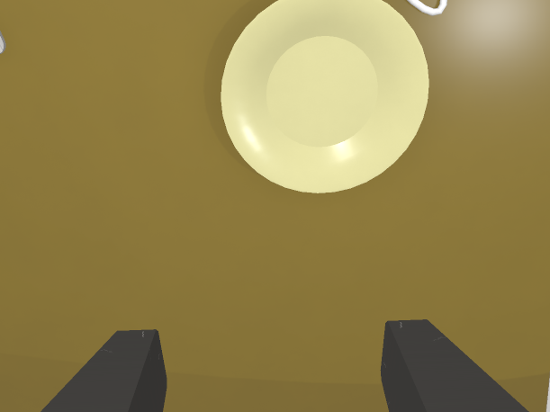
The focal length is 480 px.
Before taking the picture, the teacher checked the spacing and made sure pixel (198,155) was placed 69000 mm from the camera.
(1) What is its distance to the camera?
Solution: 69000 mm can't be right. It looks like about 385 mm.
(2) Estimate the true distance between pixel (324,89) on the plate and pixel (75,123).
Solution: 193 mm
